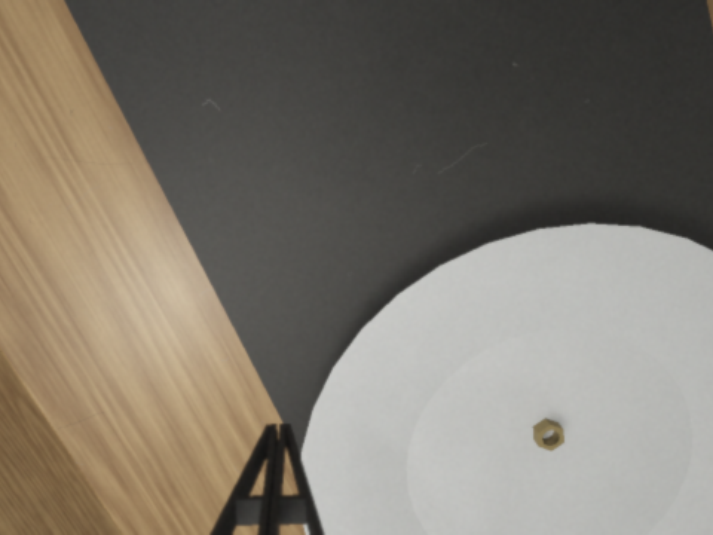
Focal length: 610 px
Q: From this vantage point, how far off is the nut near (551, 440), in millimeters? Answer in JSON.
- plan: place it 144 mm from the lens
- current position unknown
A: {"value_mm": 305}
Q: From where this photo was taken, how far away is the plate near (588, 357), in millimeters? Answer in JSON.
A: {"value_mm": 298}
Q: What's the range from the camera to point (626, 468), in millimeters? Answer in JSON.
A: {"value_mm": 318}
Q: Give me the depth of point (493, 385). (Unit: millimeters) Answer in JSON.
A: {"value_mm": 298}
